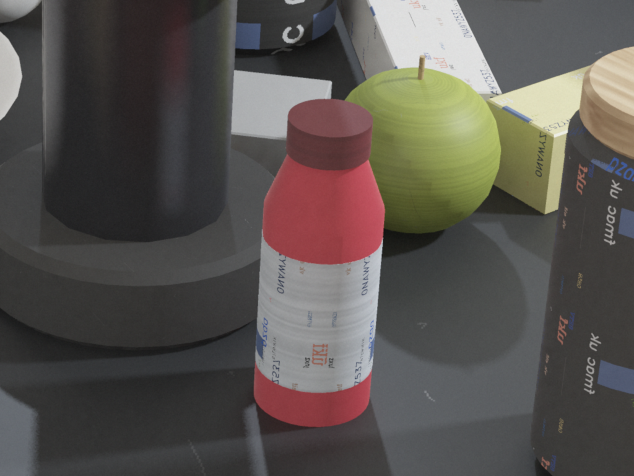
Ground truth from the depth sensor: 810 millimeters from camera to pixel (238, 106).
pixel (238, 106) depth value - 810 millimeters
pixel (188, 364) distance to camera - 702 millimeters
